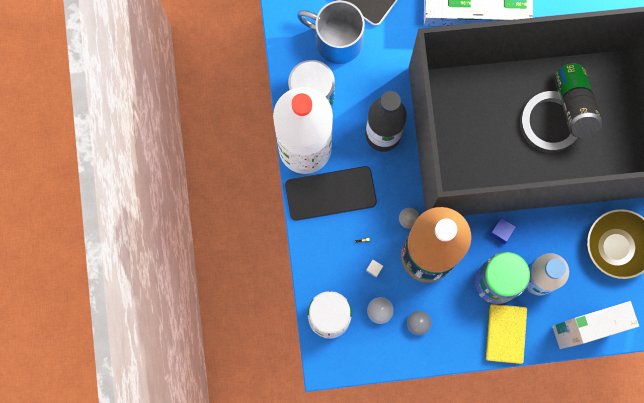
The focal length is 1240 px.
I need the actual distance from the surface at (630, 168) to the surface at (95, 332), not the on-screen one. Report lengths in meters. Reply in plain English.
Measured point to point, the surface at (630, 168) and the surface at (95, 332) are 0.95 meters apart.
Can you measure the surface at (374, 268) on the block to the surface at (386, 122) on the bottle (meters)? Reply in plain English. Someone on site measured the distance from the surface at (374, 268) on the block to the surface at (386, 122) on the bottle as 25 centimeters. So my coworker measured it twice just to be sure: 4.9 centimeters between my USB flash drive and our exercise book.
The Euclidean distance from the surface at (374, 268) on the block to the surface at (386, 122) on the bottle measures 0.25 meters.
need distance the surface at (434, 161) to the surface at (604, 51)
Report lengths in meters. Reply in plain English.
Measured point to point, the surface at (434, 161) and the surface at (604, 51) are 0.43 meters apart.
